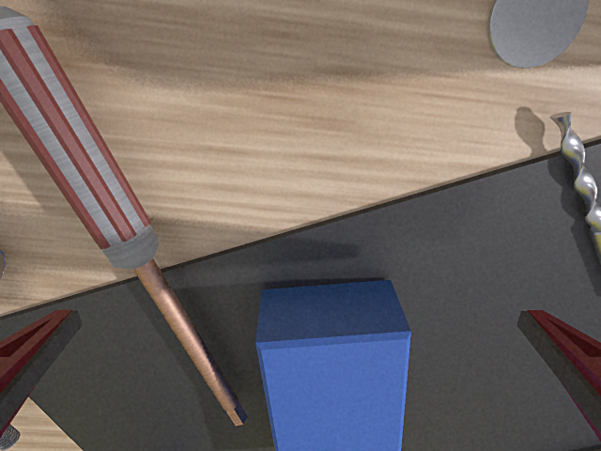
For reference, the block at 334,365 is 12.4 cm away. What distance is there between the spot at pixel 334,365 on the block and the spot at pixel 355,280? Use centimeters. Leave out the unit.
3.5

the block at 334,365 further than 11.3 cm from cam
Yes.

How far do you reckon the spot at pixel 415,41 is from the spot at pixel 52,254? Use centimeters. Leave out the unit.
14.6

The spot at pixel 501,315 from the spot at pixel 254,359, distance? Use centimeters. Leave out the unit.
10.7

